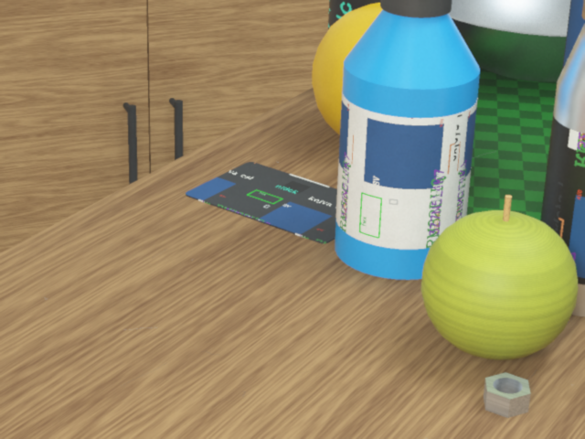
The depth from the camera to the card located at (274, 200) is 26.3 inches.
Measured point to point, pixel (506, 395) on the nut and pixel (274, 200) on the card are 8 inches apart.
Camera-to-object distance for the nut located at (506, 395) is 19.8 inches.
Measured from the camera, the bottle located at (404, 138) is 22.4 inches away.
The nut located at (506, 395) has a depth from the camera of 19.8 inches.
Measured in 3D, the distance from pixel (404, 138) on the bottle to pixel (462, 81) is 1.3 inches.
